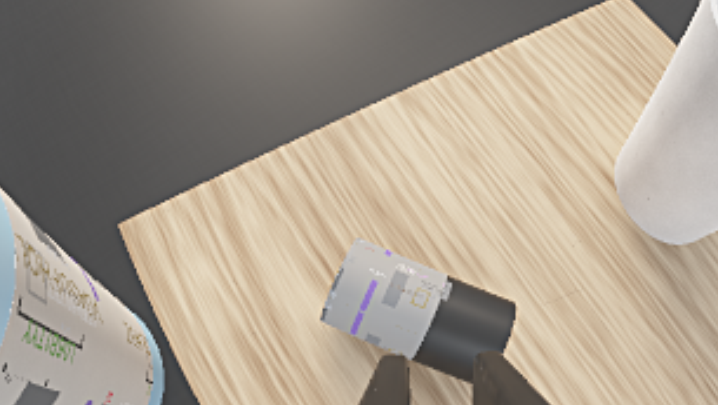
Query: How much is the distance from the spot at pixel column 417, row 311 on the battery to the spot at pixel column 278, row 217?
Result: 7.5 cm
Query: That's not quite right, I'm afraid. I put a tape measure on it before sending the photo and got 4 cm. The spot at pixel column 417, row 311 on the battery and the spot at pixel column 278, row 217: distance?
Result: 4 cm
